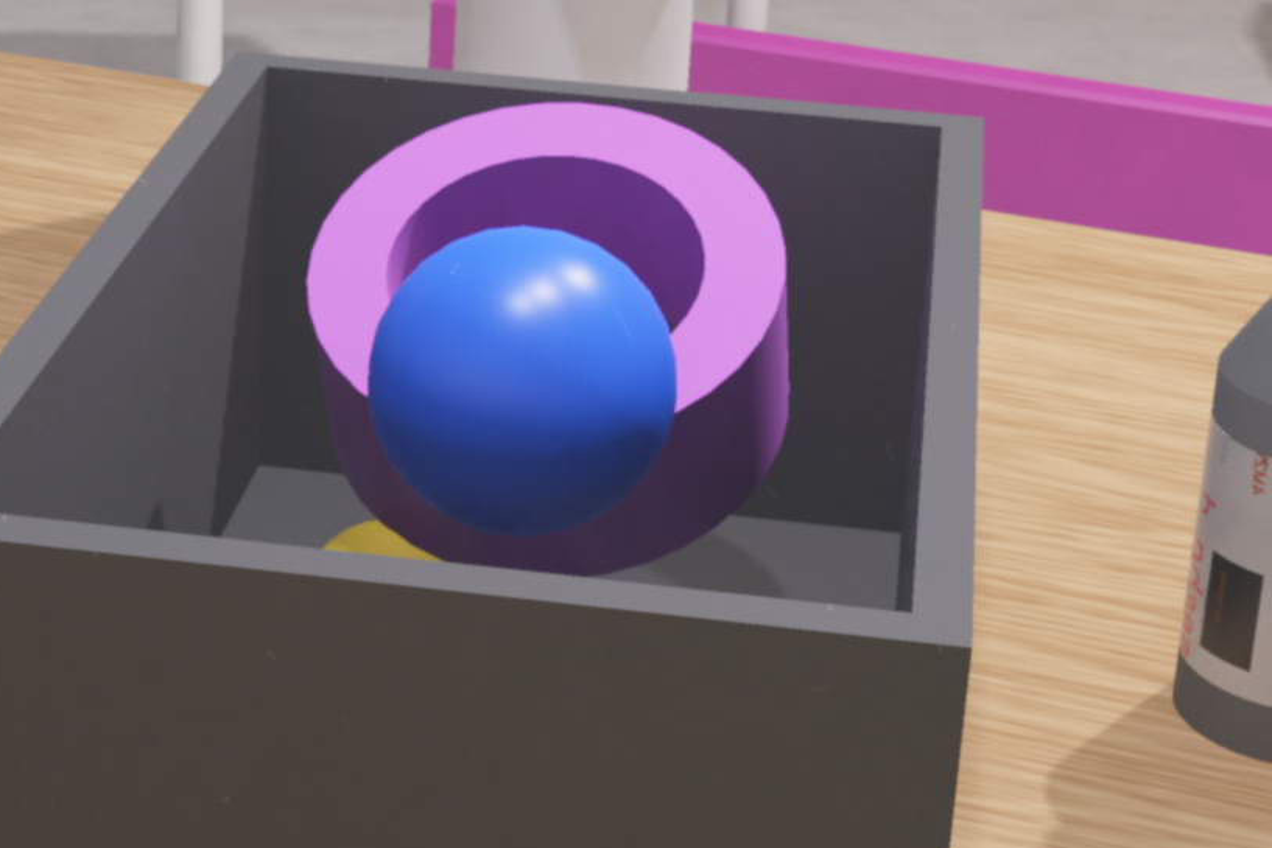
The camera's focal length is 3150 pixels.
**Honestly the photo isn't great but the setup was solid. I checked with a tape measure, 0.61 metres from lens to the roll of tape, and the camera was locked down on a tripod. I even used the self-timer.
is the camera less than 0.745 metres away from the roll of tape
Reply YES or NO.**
YES.

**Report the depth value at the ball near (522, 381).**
0.505 metres.

